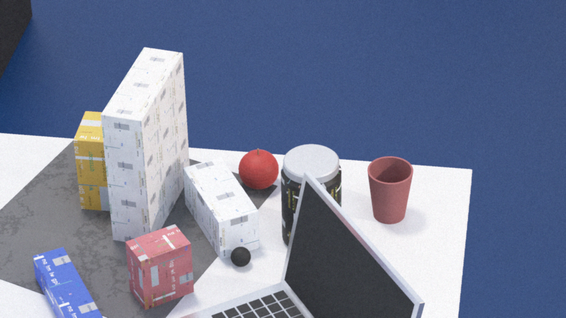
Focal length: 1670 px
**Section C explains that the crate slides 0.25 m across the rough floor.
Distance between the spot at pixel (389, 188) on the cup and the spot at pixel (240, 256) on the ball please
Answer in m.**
0.24

